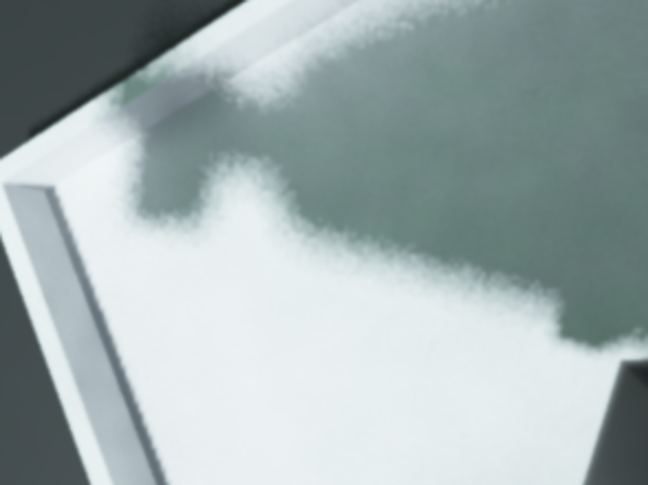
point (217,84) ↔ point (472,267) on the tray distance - 5.7cm.
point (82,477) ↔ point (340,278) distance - 6.9cm.
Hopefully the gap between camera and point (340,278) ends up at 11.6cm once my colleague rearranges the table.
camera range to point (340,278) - 12.3cm.
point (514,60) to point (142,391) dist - 8.9cm.
